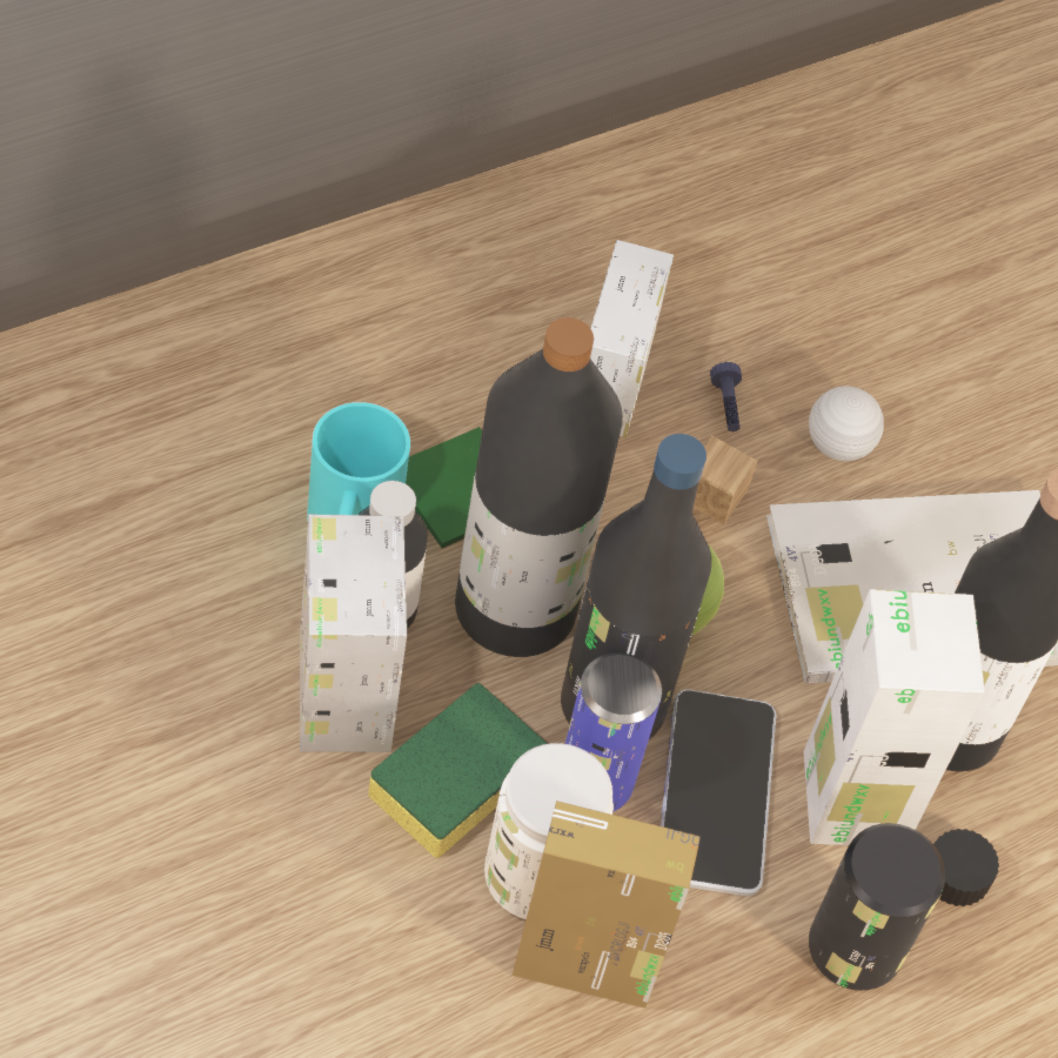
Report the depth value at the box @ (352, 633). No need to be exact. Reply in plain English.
The camera depth at the box @ (352, 633) is 161cm.
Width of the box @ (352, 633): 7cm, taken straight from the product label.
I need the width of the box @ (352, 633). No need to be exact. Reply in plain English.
Measured across, the box @ (352, 633) comes to 7cm.
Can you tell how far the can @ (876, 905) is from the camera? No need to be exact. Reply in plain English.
The camera is separated from the can @ (876, 905) by 168cm.
